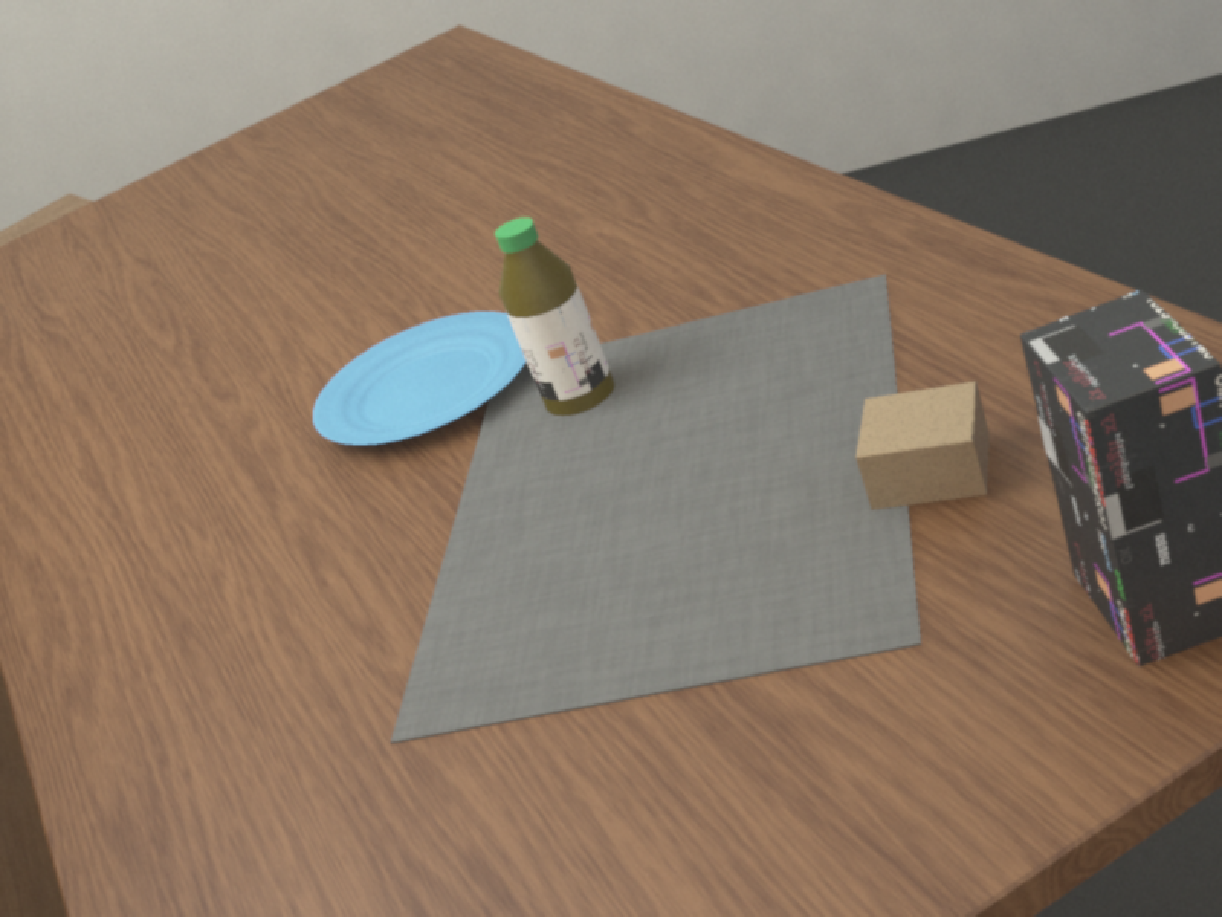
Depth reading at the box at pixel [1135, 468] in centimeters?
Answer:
81.2
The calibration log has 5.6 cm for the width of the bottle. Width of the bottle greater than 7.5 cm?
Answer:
no
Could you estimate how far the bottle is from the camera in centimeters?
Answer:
125.4
